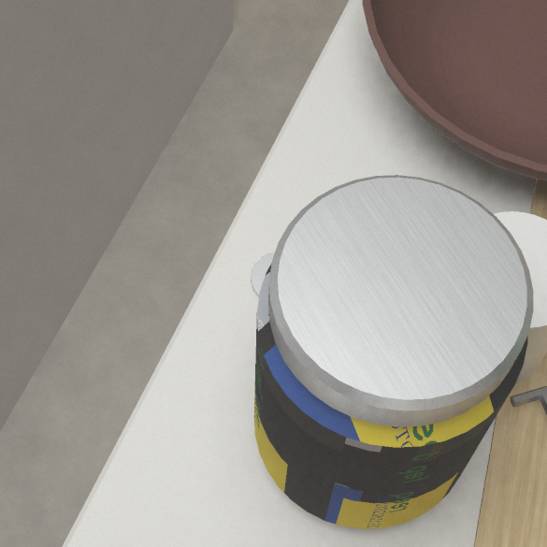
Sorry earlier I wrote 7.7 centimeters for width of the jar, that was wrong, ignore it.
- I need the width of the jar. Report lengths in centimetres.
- Just about 6.7 centimeters.
